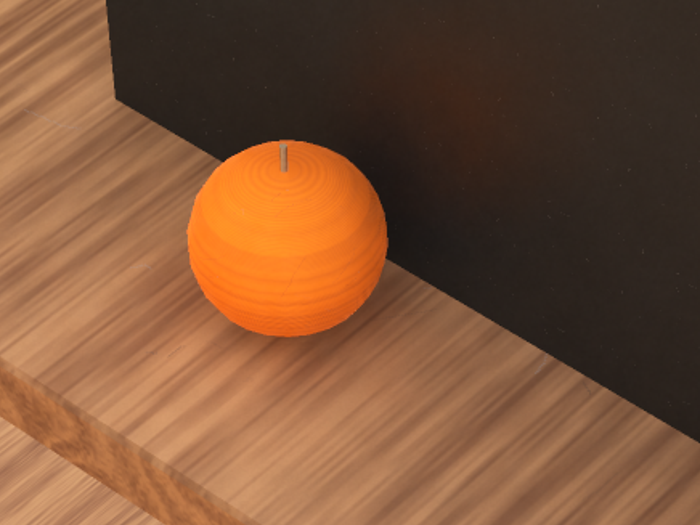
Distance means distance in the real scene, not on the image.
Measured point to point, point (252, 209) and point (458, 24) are 3.6 inches apart.
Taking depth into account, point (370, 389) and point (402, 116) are 3.5 inches apart.
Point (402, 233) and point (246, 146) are 2.8 inches apart.
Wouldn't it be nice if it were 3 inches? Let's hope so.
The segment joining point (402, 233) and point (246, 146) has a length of 2.8 inches.
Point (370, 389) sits 40 inches from the camera.
